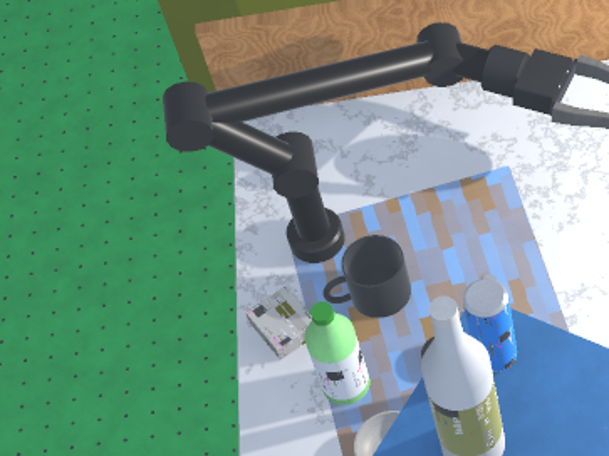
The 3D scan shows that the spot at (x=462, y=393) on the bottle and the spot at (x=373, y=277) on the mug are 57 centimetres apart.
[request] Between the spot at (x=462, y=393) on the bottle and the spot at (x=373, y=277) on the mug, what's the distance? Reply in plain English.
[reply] That's given as 57 centimetres.
